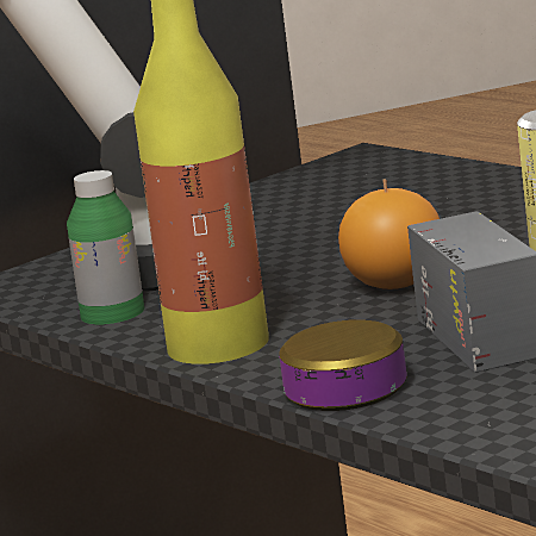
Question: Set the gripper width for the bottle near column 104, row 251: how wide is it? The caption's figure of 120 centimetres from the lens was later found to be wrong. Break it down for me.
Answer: Distance ≈ 149.3 cm
Opposite edges: (70, 251), (135, 242)
Size in pixels = √((135 - 70)² + (251 - 242)²) = 66 px
Focal length ≈ 1910 px
Actual size = distance × size in pixels / focal length = 149.3 × 66 / 1910 = 5.2 cm
